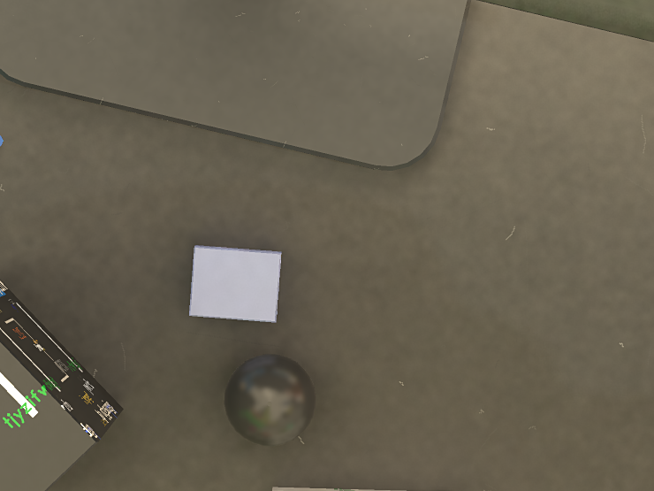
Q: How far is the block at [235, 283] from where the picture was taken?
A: 1.25m
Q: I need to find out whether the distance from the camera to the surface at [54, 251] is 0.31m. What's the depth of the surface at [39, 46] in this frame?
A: 1.26m
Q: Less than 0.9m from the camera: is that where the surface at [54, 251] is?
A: No
